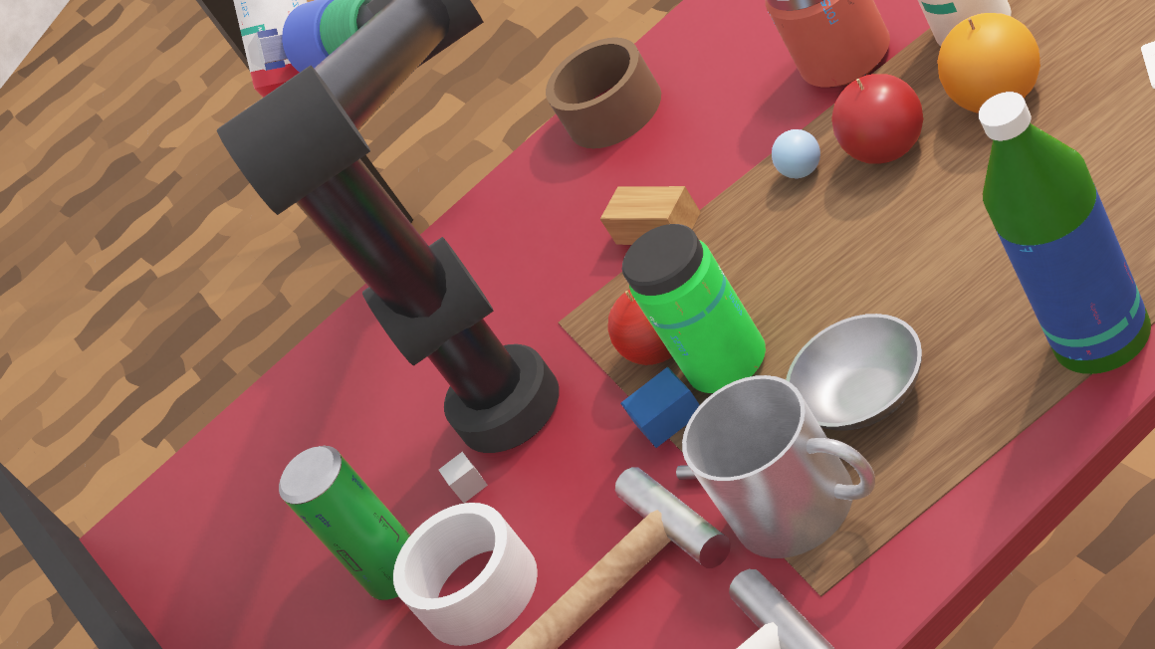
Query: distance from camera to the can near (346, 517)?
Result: 151 centimeters.
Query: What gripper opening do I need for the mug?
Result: 9 centimeters.
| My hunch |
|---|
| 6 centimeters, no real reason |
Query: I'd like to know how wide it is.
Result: 9 centimeters.
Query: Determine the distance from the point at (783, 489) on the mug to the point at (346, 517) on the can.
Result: 34 centimeters.
